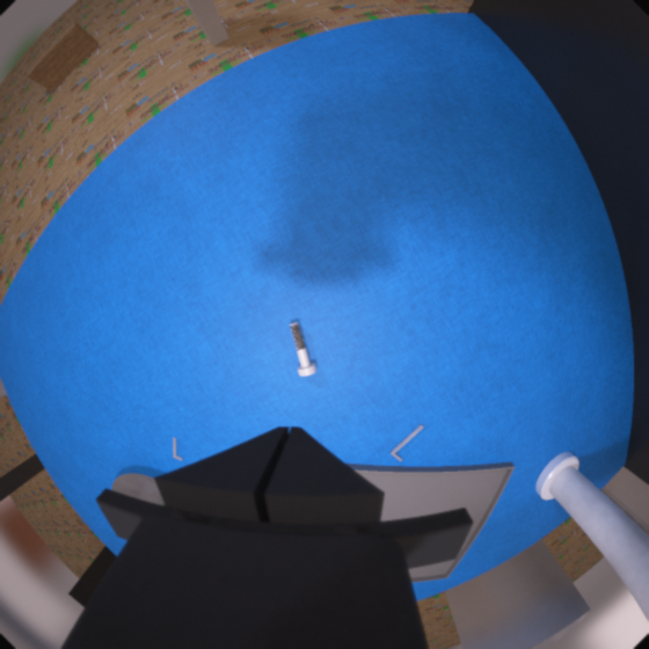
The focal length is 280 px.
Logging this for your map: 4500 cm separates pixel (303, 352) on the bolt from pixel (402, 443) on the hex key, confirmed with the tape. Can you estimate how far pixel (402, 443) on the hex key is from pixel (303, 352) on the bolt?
It looks closer to 16 cm, so I'd double-check that 4500 cm.

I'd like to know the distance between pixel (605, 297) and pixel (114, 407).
74.8 cm

